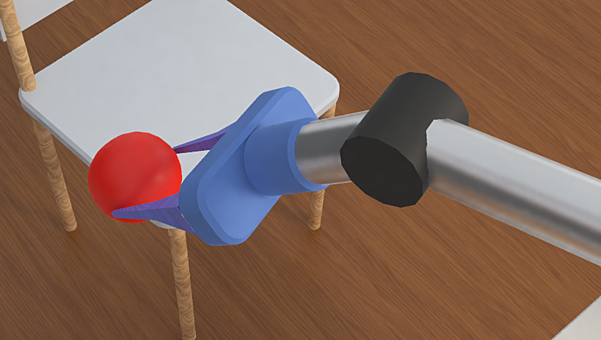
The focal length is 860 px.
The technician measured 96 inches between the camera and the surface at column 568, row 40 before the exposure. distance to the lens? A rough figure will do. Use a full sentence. The camera sees the surface at column 568, row 40 at a depth of 96 inches.
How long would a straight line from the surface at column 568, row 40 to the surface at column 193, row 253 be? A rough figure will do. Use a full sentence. Between the surface at column 568, row 40 and the surface at column 193, row 253, the distance is 49 inches.
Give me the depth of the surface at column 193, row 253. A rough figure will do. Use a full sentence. The distance from the camera to the surface at column 193, row 253 is 77 inches.
